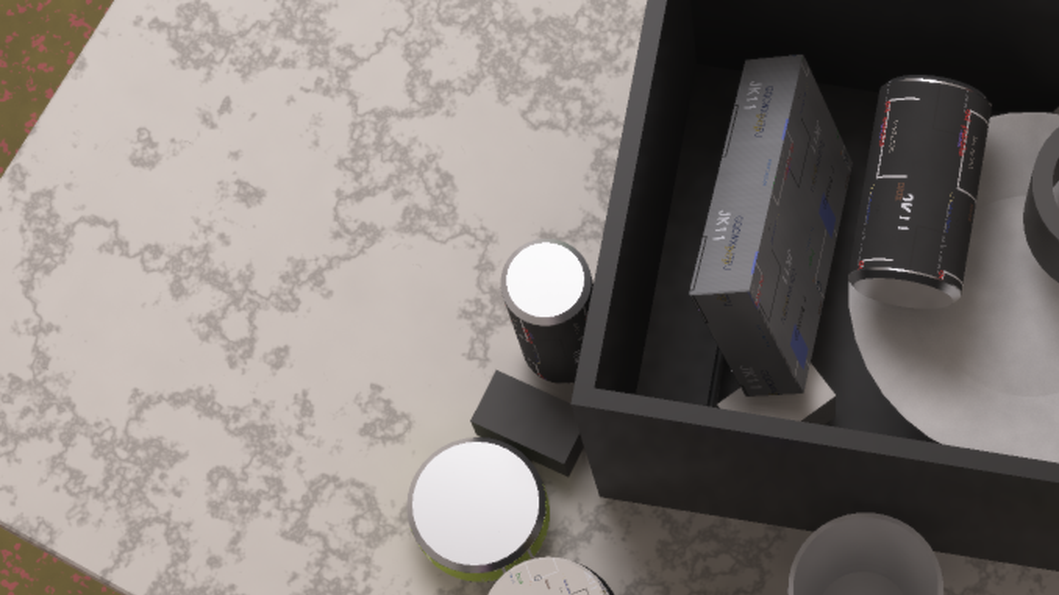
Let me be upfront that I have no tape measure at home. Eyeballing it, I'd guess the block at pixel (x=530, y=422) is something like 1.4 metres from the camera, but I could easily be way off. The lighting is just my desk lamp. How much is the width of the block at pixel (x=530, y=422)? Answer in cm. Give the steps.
Depth ~ 177.7 cm
Opposite edges: (519, 451), (546, 393)
Apparent span = sqrt((546 - 519)**2 + (451 - 393)**2) = 64 px
Focal length ~ 2910 px
Actual span = depth * apparent span / focal length = 177.7 * 64 / 2910 = 3.9 cm
